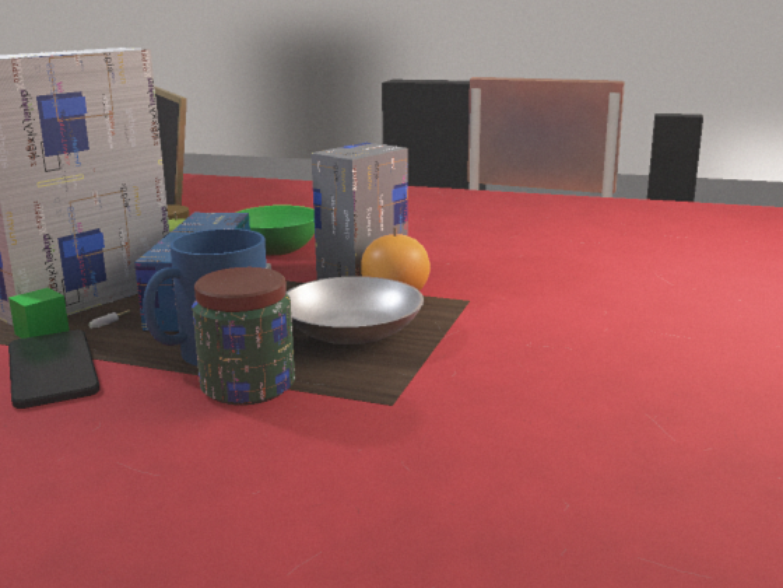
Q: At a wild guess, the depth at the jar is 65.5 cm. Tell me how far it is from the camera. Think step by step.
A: Physical span ≈ 11.8 cm
Endpoints: (239, 267), (247, 403)
Span in pixels = √((247 − 239)² + (403 − 267)²) = 136 px
Focal length ≈ 820 px
Distance = focal length × physical span ÷ span in pixels = 820 × 11.8 ÷ 136 = 71.1 cm
